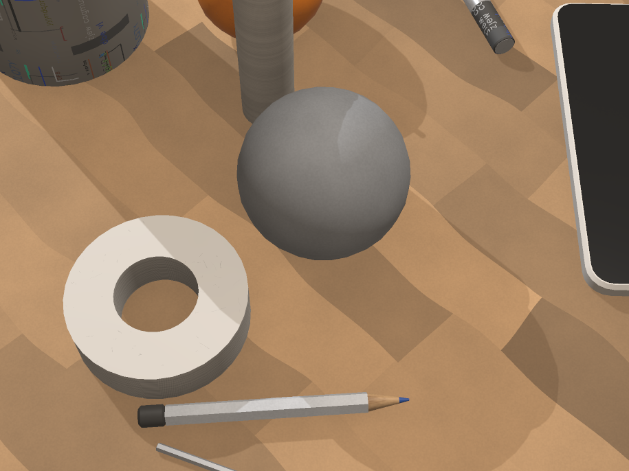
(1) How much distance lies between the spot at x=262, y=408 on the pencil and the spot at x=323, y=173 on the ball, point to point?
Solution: around 8.9 cm
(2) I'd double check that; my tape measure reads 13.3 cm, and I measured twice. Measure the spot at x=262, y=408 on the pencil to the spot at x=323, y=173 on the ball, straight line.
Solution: 13.3 cm
